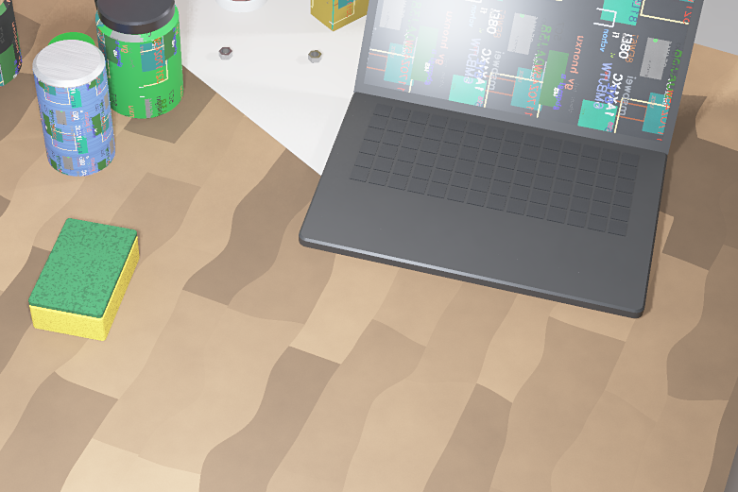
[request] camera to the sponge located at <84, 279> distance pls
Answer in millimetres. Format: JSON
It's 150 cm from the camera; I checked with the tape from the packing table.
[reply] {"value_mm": 1500}
